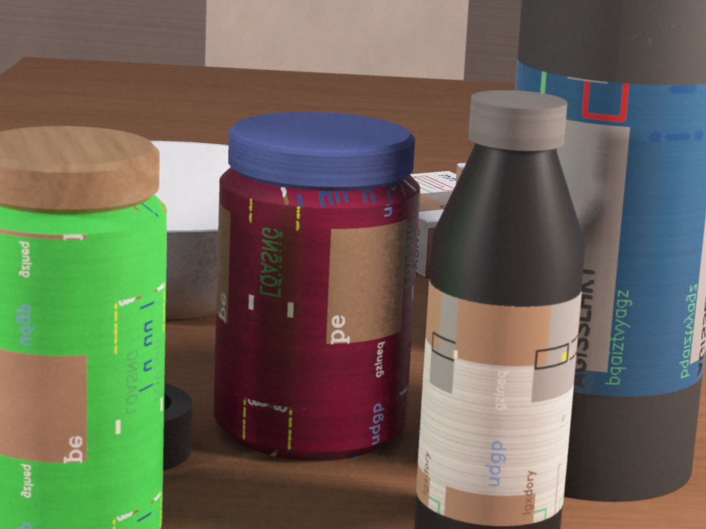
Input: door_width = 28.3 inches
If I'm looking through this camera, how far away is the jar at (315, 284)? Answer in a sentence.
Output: It's about 24.1 inches away.
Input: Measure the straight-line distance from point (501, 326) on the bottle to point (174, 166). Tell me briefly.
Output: Just about 15.1 inches.
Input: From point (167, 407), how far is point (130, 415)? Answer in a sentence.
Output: It's about 4.4 inches.
